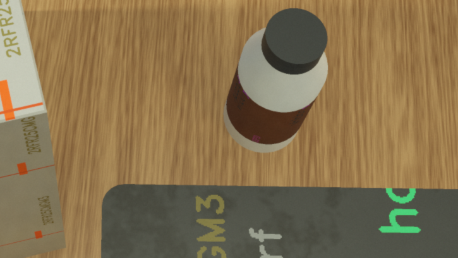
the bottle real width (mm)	43
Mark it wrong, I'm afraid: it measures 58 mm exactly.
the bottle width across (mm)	58
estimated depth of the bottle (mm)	639
